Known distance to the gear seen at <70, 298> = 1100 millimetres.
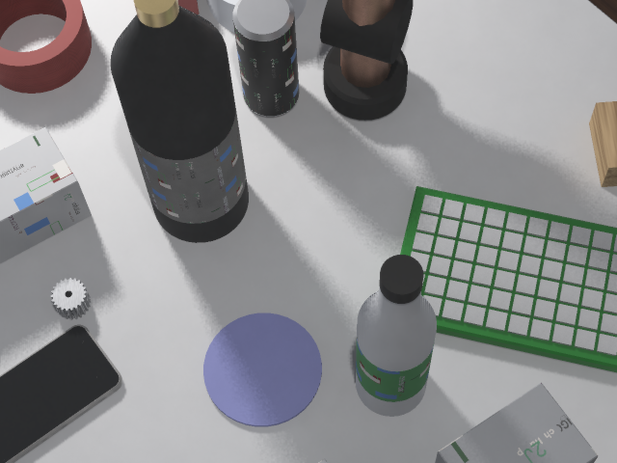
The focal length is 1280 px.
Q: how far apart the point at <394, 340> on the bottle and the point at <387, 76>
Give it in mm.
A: 328
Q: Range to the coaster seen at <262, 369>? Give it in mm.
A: 1087
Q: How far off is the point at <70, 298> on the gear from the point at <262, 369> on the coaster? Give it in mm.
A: 177
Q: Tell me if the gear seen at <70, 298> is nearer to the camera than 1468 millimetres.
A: yes
